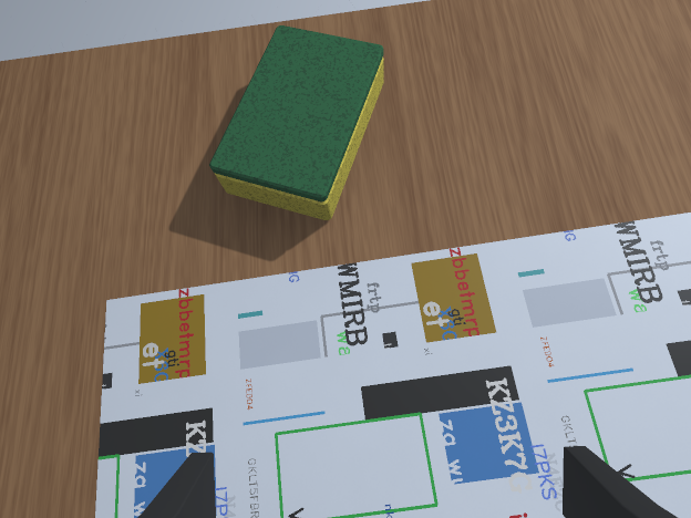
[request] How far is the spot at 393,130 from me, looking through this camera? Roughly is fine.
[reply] approx. 26 cm
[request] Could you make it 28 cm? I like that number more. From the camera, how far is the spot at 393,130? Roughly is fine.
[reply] approx. 26 cm
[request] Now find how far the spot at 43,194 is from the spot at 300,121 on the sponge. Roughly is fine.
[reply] approx. 15 cm
